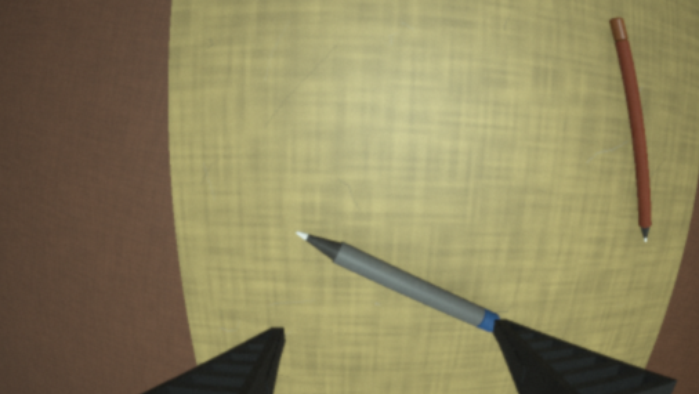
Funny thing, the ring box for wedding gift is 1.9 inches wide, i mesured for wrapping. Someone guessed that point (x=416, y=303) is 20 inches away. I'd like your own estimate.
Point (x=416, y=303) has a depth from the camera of 6.8 inches.
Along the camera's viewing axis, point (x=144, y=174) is 6.3 inches out.
